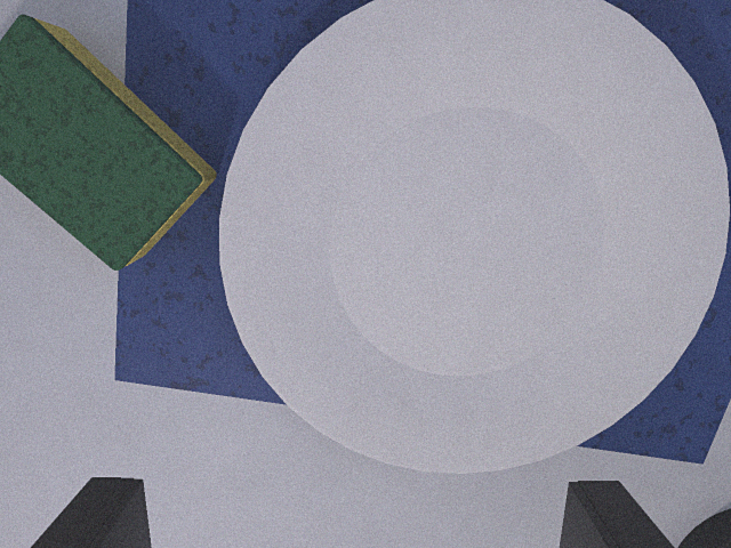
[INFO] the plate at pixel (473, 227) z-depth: 0.25 m
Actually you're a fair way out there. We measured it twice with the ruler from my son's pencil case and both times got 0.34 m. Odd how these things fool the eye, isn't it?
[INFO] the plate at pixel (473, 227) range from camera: 0.34 m
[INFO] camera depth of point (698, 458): 0.4 m
